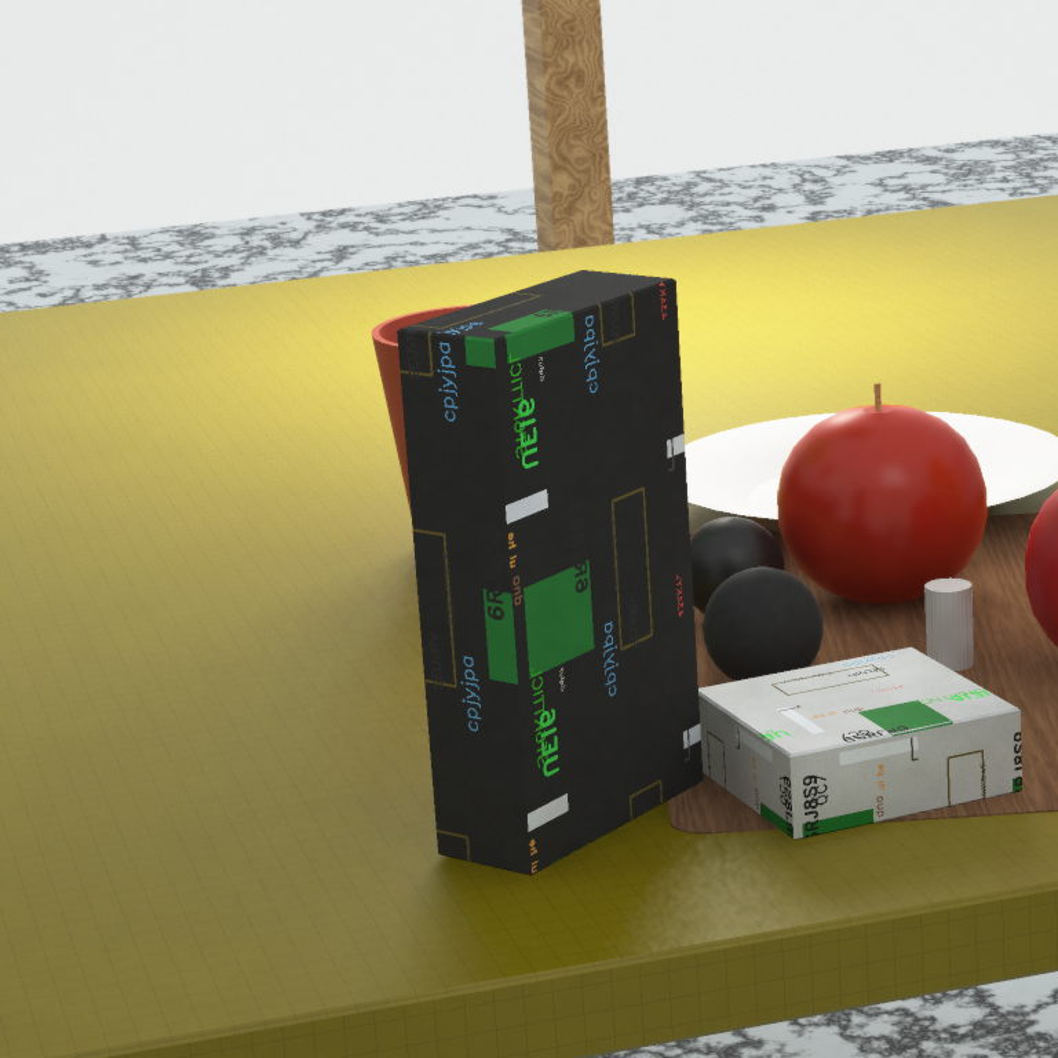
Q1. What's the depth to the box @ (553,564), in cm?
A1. Around 99.1 centimetres

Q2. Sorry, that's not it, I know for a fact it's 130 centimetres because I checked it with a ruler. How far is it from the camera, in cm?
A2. 130 centimetres

